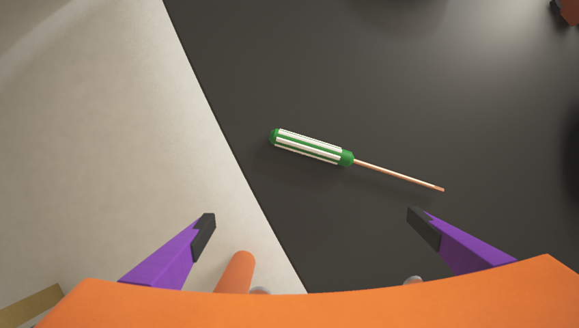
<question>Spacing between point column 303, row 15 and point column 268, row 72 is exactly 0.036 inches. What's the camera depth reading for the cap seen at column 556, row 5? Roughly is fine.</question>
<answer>8 inches</answer>
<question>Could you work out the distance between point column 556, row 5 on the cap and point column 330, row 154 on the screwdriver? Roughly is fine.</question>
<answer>14 inches</answer>
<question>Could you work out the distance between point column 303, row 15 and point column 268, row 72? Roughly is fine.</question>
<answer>That 0.036 inches doesn't fit this picture. I'd estimate 2 inches.</answer>
